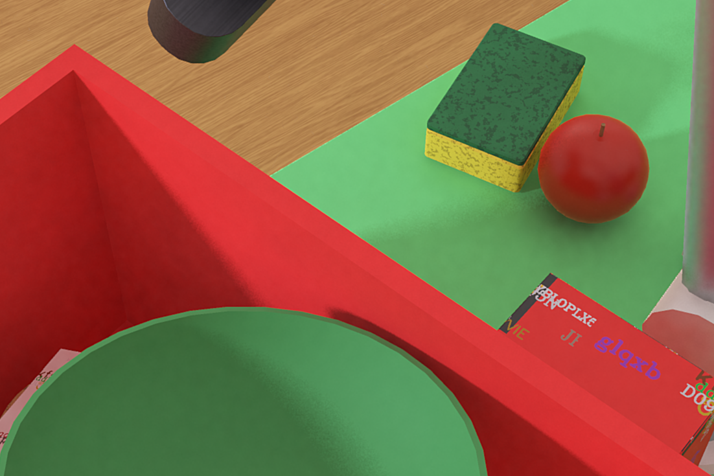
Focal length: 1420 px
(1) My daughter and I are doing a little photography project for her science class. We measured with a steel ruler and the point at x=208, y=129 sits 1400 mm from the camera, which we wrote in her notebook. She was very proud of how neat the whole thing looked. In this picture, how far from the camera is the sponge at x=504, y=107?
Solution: ~729 mm.
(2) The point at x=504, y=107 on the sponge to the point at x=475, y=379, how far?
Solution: ~275 mm.
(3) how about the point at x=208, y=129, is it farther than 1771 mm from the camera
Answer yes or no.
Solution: No.
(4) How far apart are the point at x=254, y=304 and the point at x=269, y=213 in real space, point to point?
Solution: ~70 mm.
